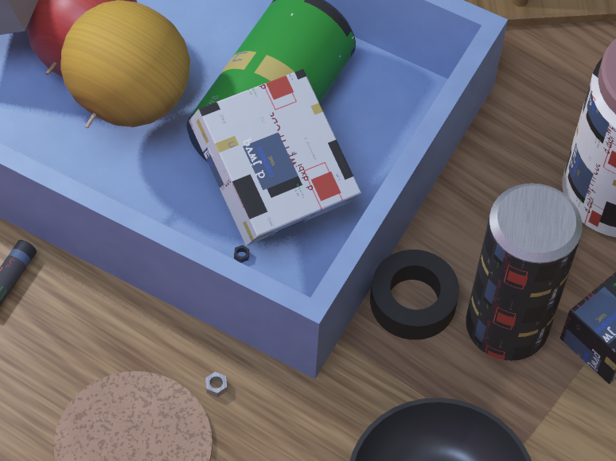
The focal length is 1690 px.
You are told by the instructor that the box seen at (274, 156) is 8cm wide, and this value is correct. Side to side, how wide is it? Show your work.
Physical span ≈ 8.0 cm, as given
No estimate is needed, so the answer is 8.0 cm.
